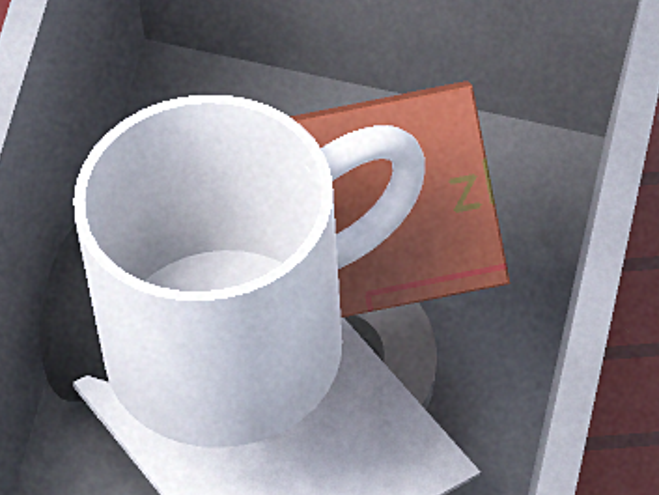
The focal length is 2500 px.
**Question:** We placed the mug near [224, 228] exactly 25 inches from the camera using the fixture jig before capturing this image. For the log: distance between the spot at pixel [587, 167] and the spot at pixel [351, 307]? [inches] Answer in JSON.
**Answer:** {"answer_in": 5}

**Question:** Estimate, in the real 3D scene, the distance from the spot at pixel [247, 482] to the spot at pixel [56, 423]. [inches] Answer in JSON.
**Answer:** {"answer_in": 3}

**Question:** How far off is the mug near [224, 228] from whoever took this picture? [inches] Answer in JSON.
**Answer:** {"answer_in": 25}

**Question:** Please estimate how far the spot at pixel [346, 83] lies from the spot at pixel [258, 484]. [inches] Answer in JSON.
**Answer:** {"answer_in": 6}

